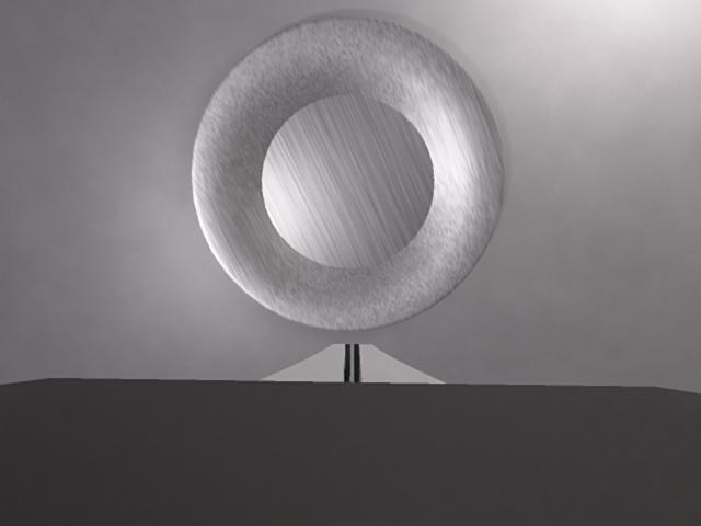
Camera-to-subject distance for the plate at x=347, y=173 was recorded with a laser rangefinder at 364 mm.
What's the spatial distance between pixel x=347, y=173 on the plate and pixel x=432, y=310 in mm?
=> 137 mm
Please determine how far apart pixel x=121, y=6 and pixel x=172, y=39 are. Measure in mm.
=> 41 mm
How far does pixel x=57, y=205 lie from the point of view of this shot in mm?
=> 377 mm
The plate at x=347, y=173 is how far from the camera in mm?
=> 364 mm
